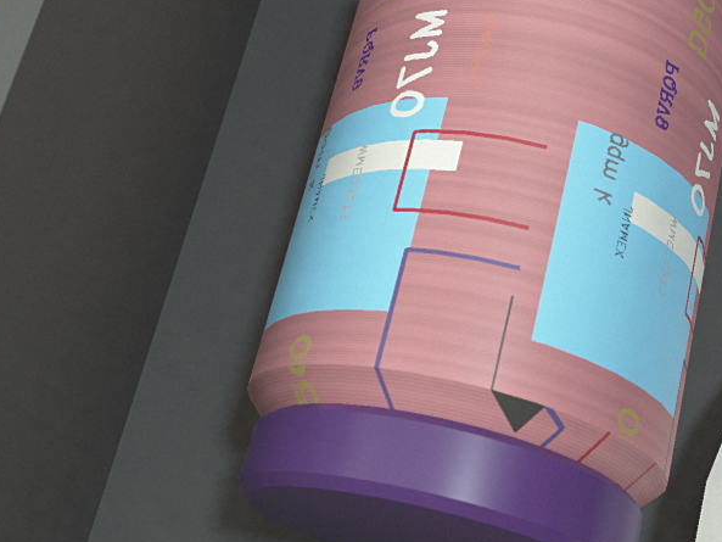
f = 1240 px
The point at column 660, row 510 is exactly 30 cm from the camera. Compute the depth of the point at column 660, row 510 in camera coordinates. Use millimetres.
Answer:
300 millimeters
